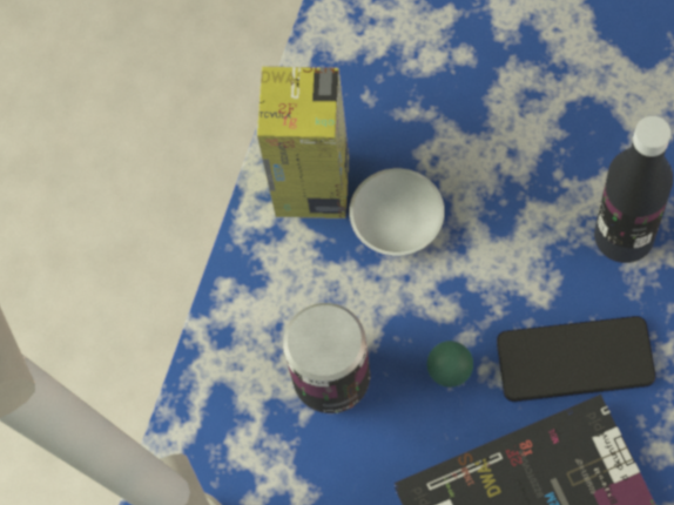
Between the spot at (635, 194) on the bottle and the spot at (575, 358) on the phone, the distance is 0.19 m.
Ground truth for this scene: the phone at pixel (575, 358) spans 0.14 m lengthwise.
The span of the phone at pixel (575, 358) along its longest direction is 0.14 m.
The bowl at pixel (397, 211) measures 0.09 m across.
